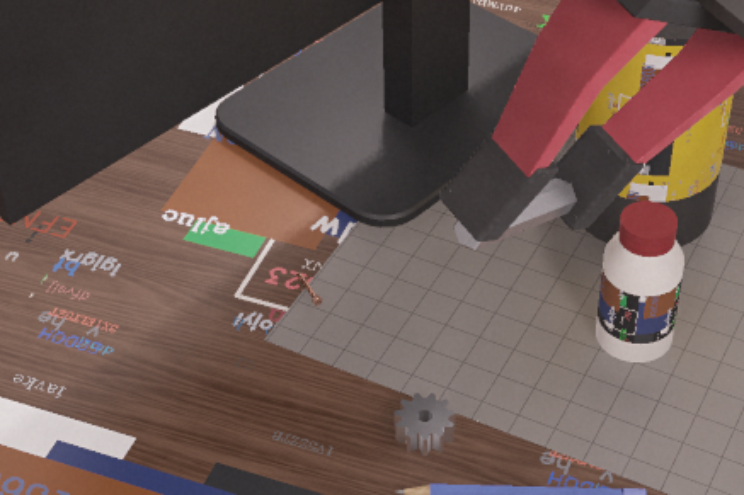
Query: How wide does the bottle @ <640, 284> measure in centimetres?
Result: 4.2 cm.
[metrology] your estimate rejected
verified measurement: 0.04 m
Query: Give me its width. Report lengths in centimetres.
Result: 4 cm.
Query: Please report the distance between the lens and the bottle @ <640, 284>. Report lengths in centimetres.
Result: 74.7 cm.
